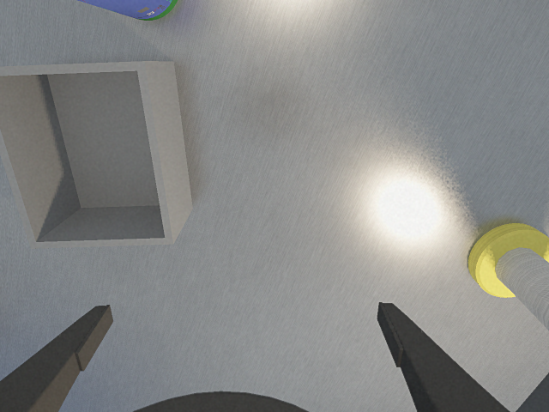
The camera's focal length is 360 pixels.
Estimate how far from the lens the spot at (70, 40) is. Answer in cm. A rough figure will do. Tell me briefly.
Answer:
Depth: 34 cm.
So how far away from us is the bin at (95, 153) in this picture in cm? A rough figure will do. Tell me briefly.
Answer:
It's roughly 37 cm from the lens.
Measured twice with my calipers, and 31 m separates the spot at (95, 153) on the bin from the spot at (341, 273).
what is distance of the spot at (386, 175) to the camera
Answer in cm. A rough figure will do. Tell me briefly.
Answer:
I'd say 39 cm.
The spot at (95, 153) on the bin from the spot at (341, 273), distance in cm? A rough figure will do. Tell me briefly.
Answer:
That 31 m doesn't fit this picture. I'd estimate 31 cm.
